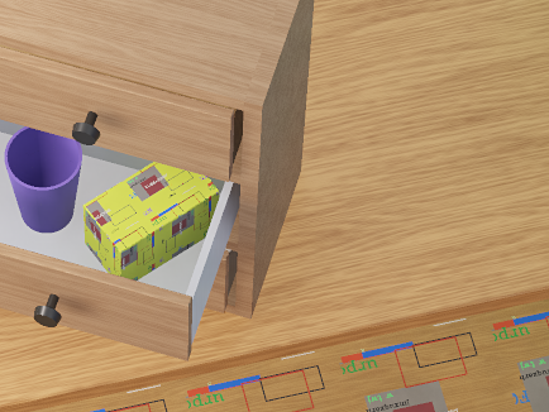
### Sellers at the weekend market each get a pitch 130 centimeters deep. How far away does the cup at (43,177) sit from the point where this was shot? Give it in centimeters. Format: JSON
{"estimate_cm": 307}

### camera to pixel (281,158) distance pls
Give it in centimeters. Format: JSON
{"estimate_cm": 308}

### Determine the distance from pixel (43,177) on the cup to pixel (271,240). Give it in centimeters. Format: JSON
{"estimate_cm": 27}

